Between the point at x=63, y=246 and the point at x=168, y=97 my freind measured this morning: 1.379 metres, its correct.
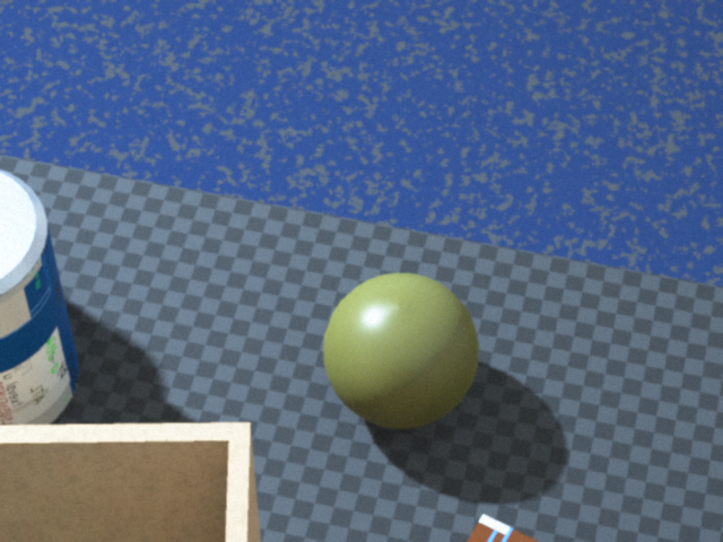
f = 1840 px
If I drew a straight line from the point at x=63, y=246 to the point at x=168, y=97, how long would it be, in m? 1.379
